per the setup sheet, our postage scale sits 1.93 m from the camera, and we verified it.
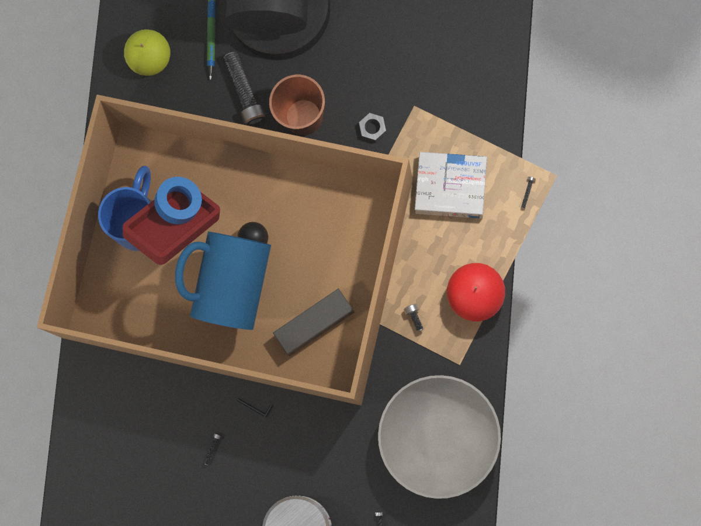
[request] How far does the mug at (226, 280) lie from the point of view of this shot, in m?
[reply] 1.88 m
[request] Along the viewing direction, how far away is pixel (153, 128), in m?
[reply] 2.02 m
